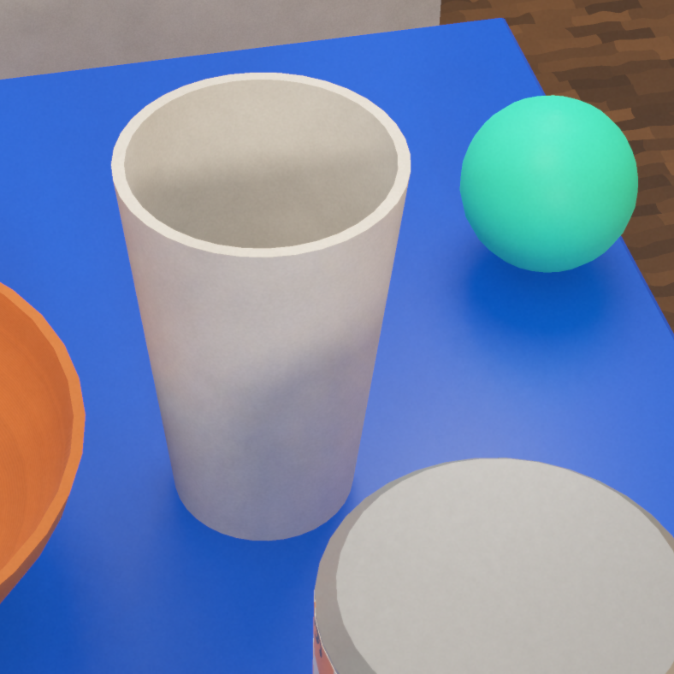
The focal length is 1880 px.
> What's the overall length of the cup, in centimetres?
12.3 cm
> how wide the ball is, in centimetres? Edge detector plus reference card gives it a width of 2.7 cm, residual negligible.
2.7 cm
